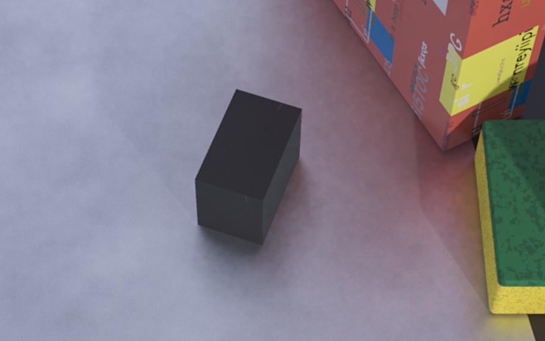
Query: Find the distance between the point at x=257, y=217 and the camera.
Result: Approximately 75.5 cm.
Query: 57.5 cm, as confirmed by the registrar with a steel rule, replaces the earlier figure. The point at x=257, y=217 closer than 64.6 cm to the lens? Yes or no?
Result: Yes.
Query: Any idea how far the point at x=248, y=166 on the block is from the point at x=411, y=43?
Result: It comes to 9 cm.
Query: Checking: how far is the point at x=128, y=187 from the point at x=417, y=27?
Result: I get 13.9 cm.
